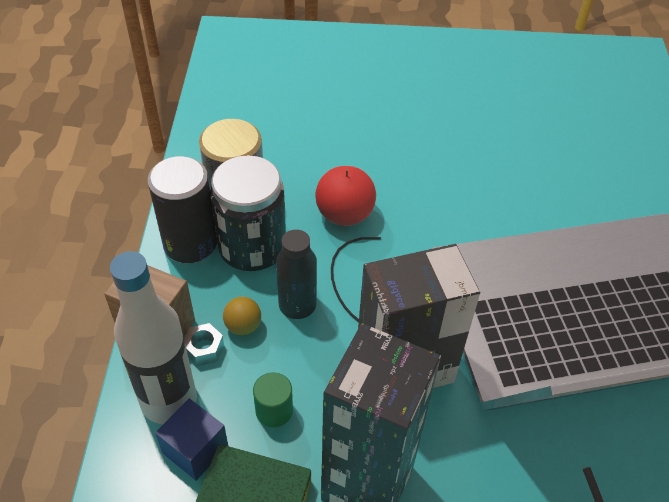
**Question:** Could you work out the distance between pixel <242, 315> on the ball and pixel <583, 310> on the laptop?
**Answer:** 0.388 m

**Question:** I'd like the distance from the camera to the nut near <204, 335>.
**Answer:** 0.863 m

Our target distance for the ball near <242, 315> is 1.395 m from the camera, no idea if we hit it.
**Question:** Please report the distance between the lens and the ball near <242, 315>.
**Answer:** 0.845 m

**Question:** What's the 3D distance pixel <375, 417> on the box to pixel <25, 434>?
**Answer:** 1.073 m

